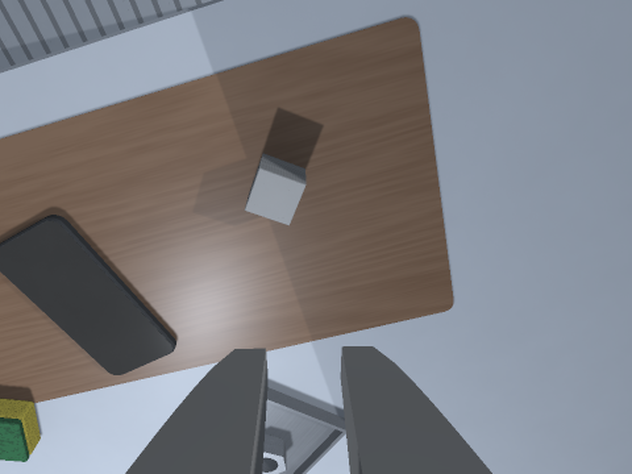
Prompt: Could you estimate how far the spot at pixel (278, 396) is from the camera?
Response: 15.8 in.

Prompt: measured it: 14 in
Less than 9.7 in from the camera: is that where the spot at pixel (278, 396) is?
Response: No.

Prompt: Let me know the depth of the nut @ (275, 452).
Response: 14.6 in.

